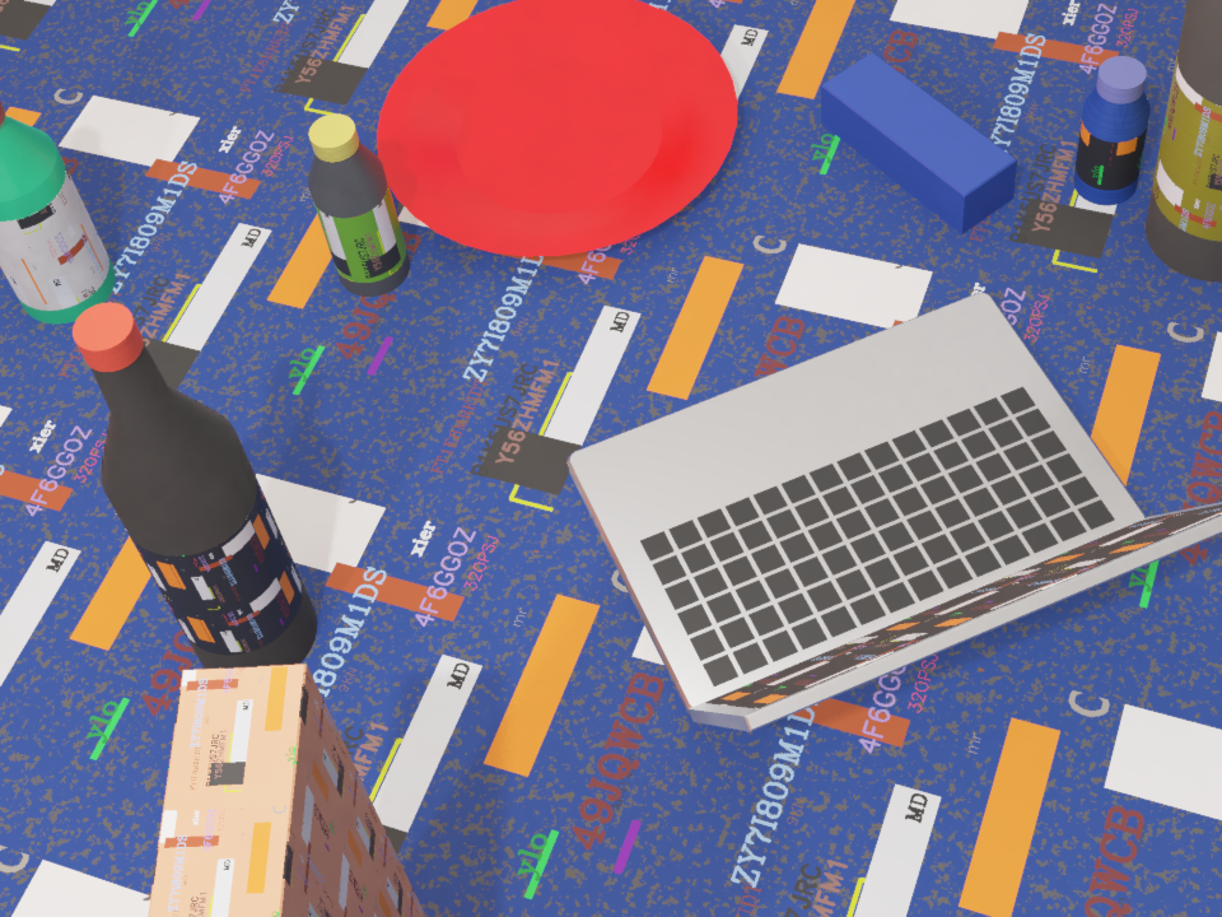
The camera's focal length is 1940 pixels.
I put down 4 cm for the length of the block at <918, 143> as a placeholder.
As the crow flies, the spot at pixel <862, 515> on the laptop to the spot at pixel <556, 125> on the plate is 41 cm.
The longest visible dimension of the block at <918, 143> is 15 cm.
